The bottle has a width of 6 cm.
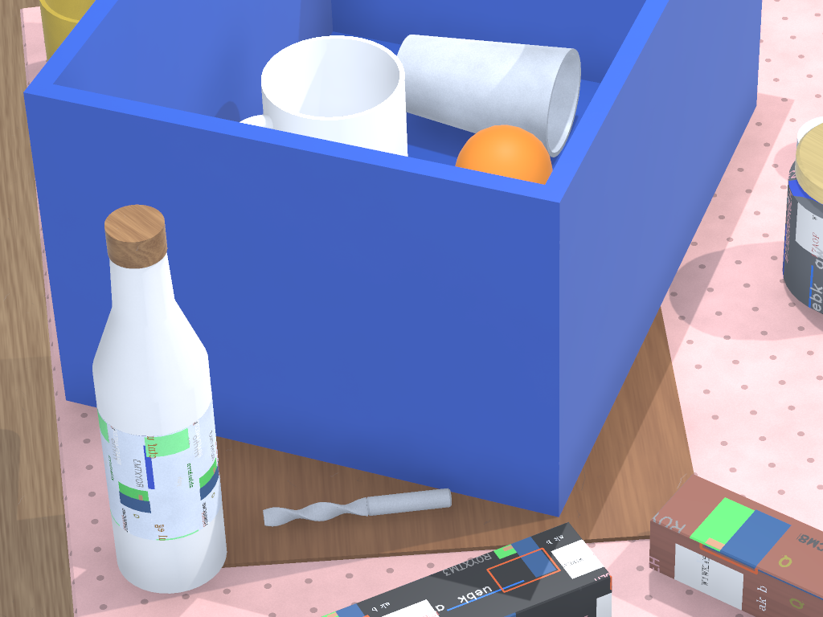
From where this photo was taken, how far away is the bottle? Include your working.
True size ≈ 6.0 cm, as given
Endpoints: (97, 405), (211, 392)
Size in pixels = √((211 - 97)² + (405 - 392)²) = 115 px
Focal length ≈ 3060 px
Depth = focal length × true size / size in pixels = 3060 × 6.0 / 115 = 159.7 cm
